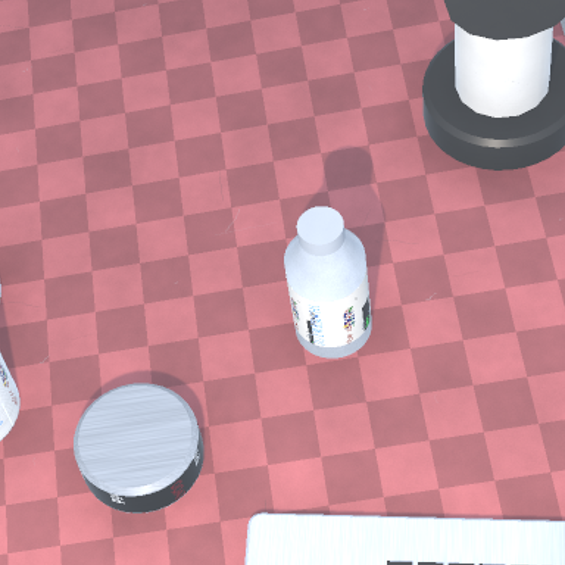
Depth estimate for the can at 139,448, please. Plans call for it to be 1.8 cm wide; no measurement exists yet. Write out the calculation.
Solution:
Physical size ~ 8.2 cm
Edges: (80, 467), (197, 428)
Size in the image = sqrt((197 - 80)**2 + (467 - 428)**2) = 123 px
Focal length ~ 1600 px
Distance = focal length * physical size / size in the image = 1600 * 8.2 / 123 = 106.7 cm
